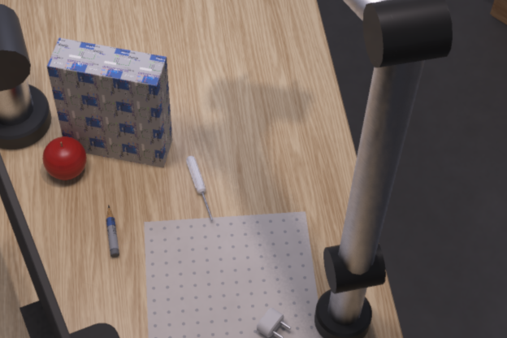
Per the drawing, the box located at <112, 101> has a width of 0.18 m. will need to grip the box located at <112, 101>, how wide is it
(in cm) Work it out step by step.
Physical size ≈ 18.0 cm (as stated)
No estimate is needed, so the answer is 18.0 cm.
